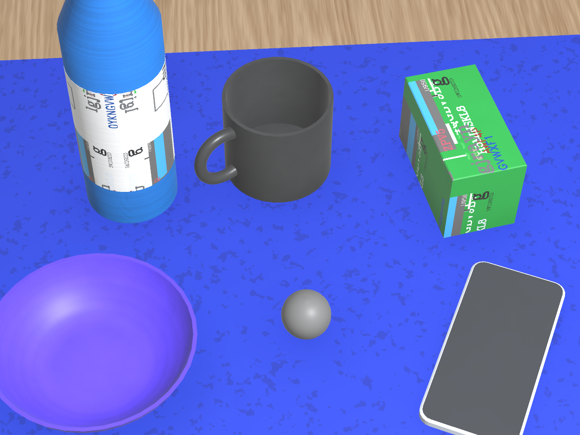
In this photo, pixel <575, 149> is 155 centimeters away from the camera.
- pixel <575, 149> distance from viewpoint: 155 centimeters
